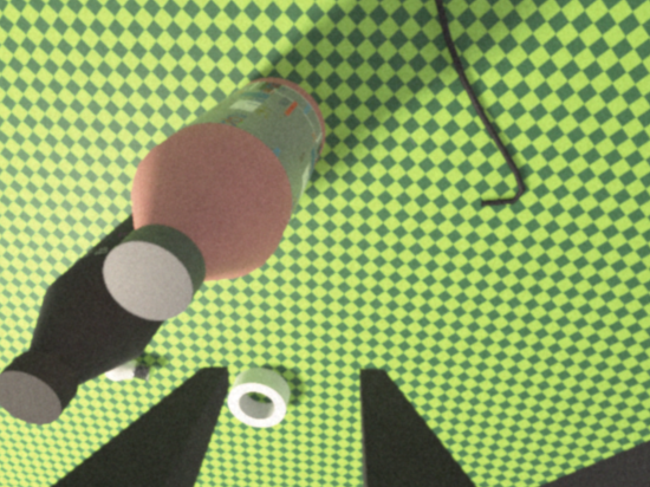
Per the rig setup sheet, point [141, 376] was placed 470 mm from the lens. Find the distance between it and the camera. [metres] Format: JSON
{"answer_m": 0.47}

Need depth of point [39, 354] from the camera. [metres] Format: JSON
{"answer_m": 0.236}

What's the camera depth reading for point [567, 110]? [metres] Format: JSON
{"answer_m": 0.333}

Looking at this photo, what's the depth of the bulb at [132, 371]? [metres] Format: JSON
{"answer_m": 0.468}

